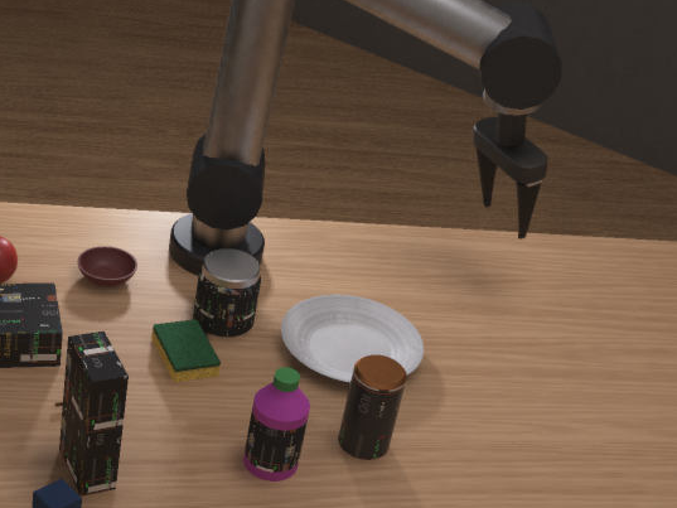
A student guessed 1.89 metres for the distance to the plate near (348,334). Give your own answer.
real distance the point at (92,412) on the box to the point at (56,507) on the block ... 0.11 metres
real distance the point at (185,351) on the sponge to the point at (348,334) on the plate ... 0.25 metres
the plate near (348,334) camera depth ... 1.91 metres
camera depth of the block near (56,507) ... 1.49 metres
